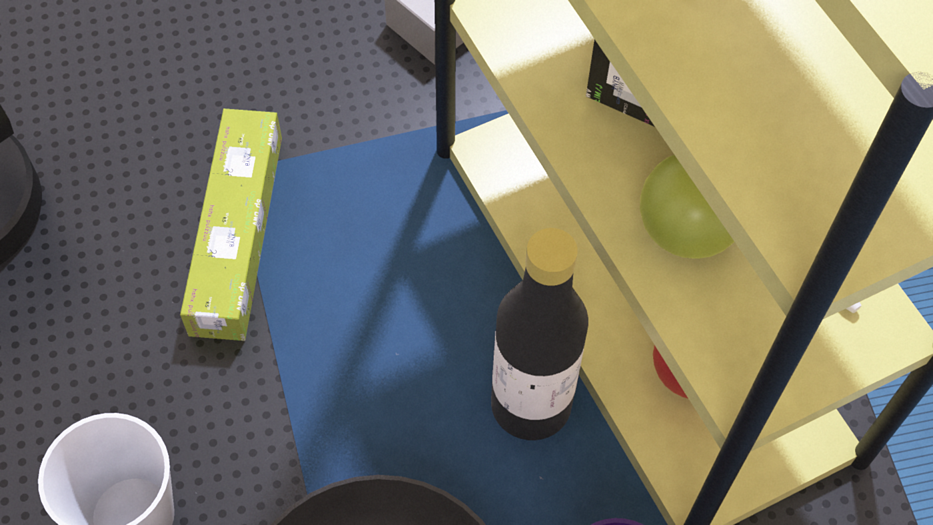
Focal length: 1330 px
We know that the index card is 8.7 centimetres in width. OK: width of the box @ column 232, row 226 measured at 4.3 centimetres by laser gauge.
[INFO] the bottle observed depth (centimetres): 73.8
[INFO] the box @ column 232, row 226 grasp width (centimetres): 4.3
